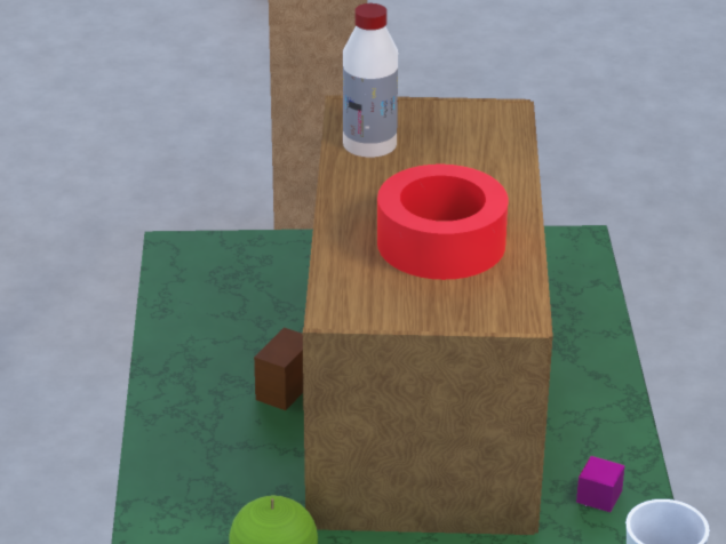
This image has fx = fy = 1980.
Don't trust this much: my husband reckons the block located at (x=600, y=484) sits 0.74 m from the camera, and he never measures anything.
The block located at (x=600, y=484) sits 1.79 m from the camera.
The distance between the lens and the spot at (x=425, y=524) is 1.78 m.
